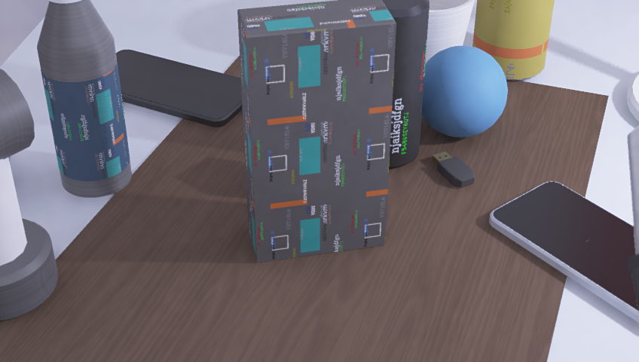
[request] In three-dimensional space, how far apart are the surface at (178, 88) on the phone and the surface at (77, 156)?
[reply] 159 mm.
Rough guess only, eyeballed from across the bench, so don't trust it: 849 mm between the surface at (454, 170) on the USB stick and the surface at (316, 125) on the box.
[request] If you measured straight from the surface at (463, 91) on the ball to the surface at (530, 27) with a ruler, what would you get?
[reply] 129 mm.
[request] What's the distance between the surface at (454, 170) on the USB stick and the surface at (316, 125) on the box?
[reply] 167 mm.
